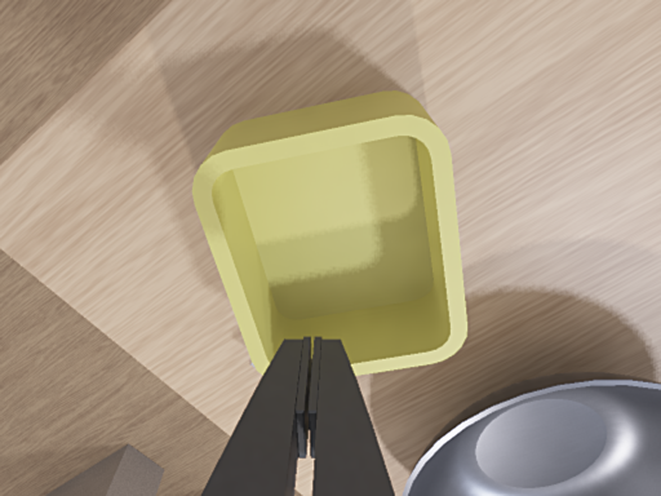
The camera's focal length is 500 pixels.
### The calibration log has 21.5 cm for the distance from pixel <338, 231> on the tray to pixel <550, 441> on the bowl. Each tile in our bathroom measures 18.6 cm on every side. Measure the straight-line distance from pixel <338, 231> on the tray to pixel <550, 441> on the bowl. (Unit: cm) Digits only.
21.5

